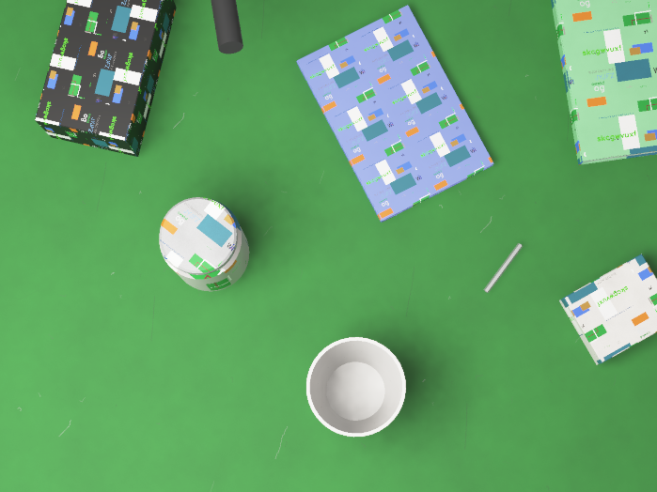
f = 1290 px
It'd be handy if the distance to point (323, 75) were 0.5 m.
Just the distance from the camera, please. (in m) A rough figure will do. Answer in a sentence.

The z-distance from the camera to point (323, 75) is 1.3 m.

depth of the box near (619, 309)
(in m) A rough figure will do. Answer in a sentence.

Measured from the camera, the box near (619, 309) is 1.2 m away.

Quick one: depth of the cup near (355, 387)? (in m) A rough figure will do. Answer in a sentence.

The camera is separated from the cup near (355, 387) by 1.2 m.

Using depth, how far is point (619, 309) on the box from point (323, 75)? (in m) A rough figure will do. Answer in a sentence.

The 3D distance between point (619, 309) on the box and point (323, 75) comes to 0.4 m.

